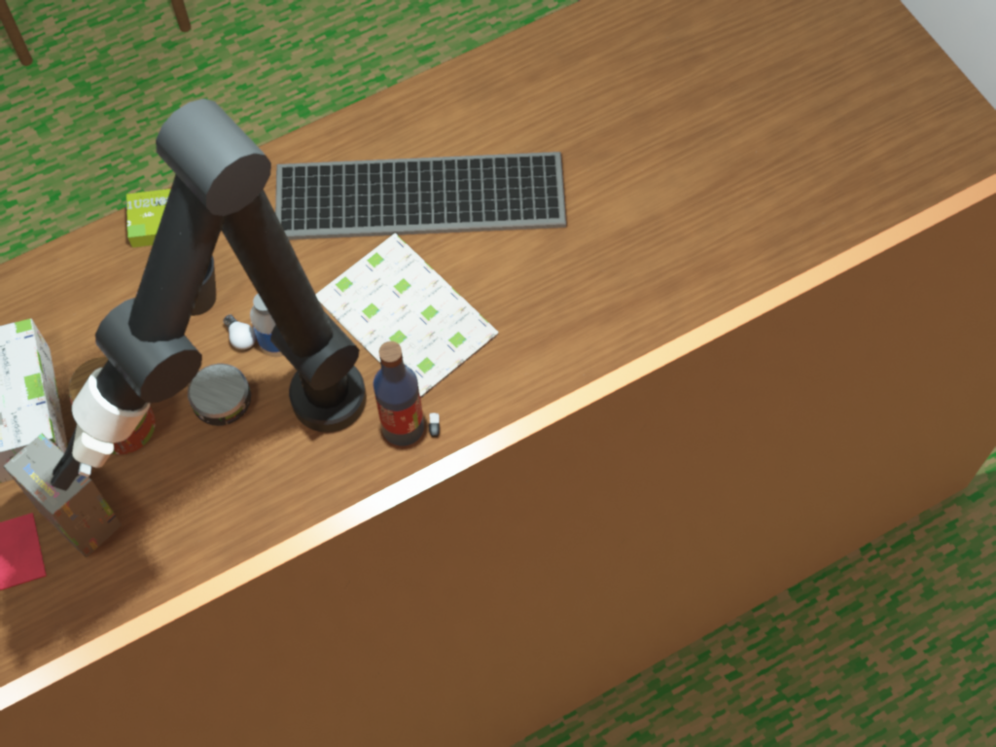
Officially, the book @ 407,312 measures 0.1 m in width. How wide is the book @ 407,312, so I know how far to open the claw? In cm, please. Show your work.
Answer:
True size ≈ 10.0 cm (given)
No estimate is needed, so the answer is 10.0 cm.
